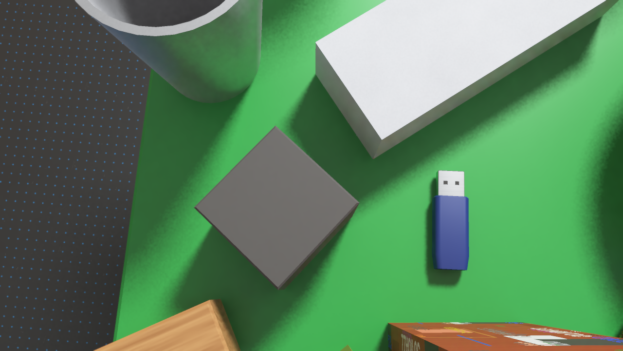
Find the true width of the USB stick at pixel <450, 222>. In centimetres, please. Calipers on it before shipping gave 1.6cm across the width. 1.6cm
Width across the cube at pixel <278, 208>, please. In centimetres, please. 4.7cm
